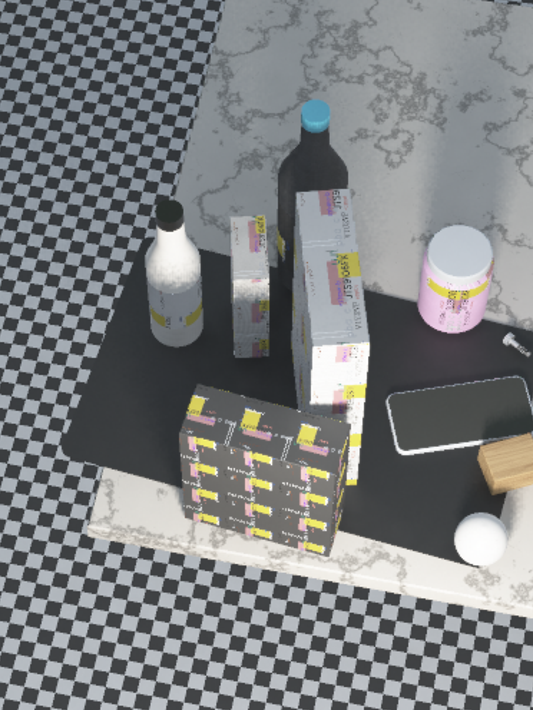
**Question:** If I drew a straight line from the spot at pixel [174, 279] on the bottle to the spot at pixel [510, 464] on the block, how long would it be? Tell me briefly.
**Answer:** Estimated: 1.4 ft.

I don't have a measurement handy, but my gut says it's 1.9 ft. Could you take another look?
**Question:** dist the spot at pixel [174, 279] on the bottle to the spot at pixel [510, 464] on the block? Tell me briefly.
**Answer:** They're about 1.4 ft apart.

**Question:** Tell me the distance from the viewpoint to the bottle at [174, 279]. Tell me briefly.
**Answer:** About 7.2 ft from the camera.

